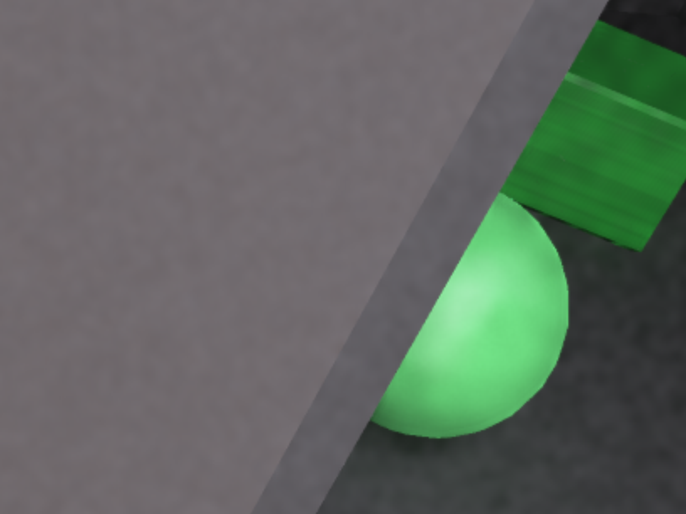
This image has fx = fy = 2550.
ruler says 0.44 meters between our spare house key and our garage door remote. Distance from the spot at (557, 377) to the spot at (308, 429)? 0.15 meters
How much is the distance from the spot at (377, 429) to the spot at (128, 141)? 0.099 meters
